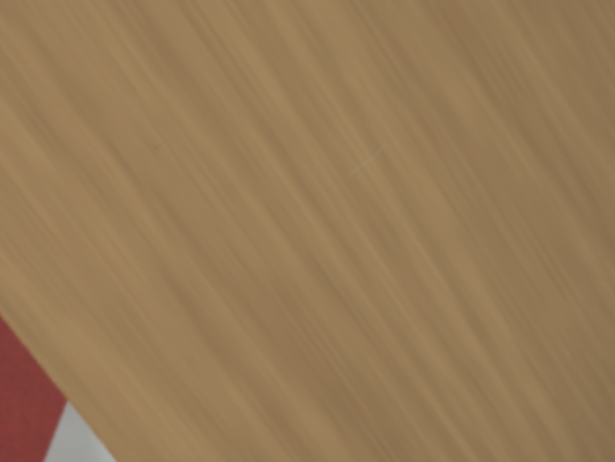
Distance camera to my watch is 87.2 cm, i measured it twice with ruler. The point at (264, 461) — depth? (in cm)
39.4 cm

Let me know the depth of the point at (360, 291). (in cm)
37.9 cm

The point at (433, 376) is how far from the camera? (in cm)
39 cm

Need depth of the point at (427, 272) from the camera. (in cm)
37.9 cm

